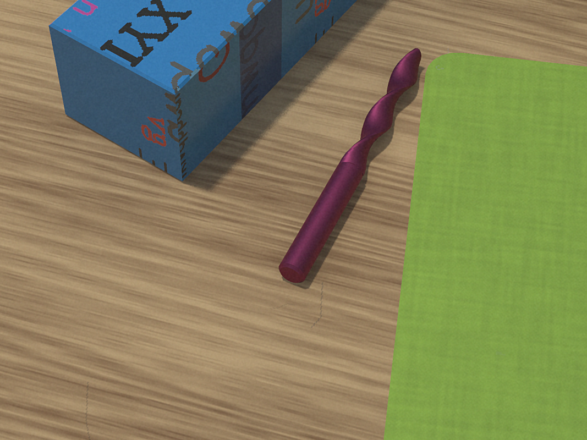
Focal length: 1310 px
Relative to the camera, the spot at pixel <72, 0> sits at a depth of 451 mm.
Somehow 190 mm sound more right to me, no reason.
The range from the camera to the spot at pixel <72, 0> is 451 mm.
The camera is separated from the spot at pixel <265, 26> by 401 mm.
